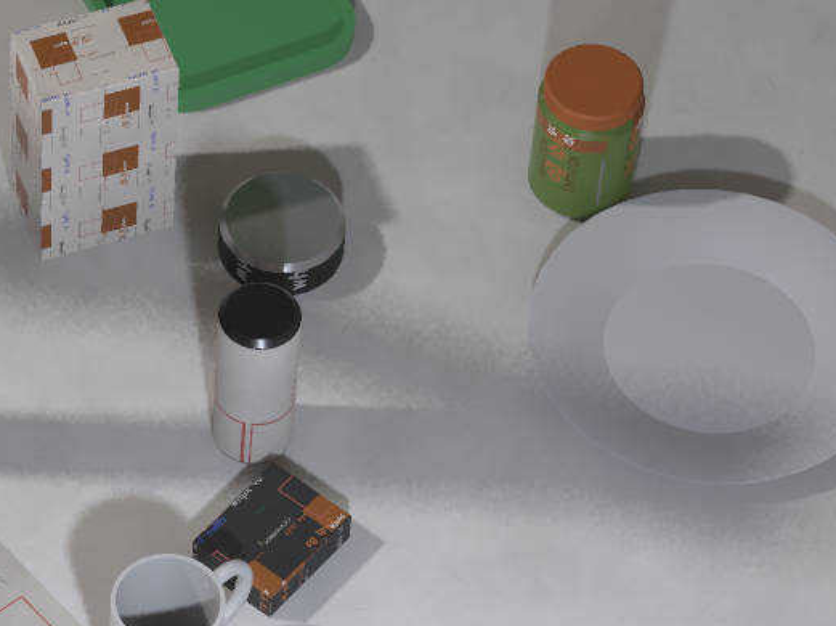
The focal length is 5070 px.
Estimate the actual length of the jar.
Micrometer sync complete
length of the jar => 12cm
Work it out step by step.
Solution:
Physical size = 12.0 cm (your figure)
So the length is 12.0 cm.
